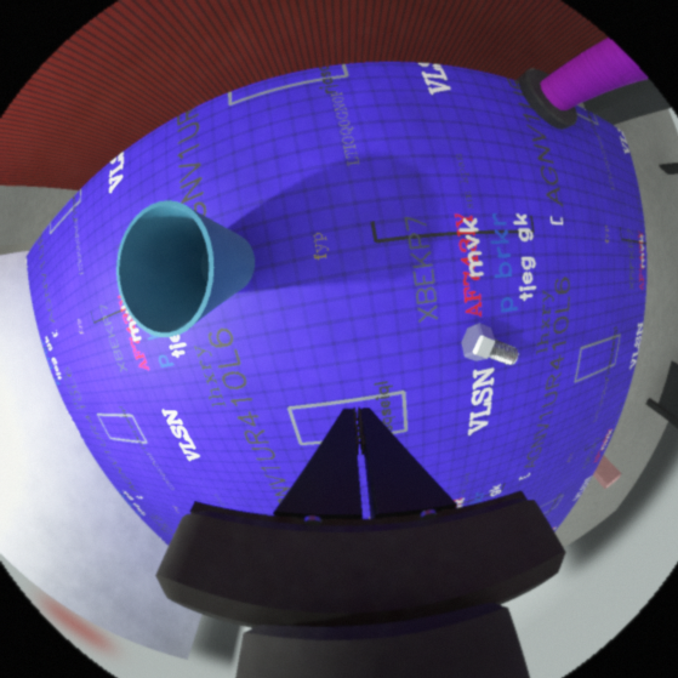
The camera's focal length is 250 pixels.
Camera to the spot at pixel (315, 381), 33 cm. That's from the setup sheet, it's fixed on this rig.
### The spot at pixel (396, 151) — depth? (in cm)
Roughly 23.9 cm

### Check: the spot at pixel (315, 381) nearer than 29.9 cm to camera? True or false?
False

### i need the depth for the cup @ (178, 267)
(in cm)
Roughly 24.1 cm

